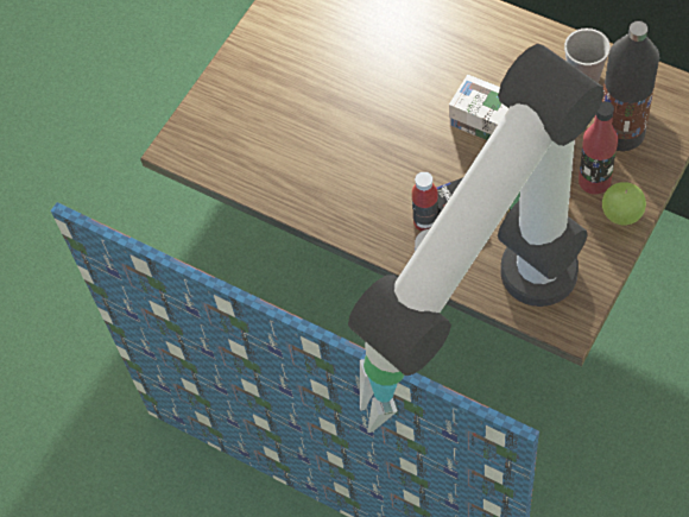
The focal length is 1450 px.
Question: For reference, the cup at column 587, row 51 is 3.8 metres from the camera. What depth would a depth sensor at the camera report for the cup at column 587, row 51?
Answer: 3.8 metres.

